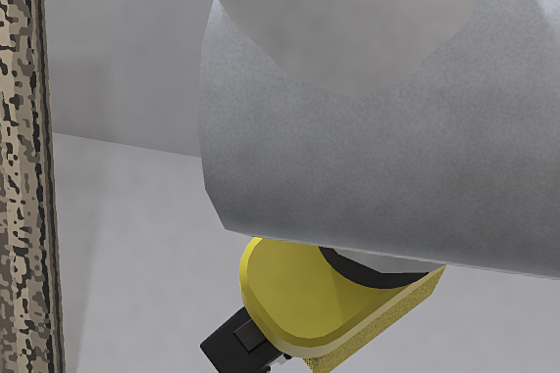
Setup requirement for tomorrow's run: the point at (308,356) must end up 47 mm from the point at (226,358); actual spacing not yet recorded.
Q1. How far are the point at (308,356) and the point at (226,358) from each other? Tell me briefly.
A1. Estimated: 38 mm.

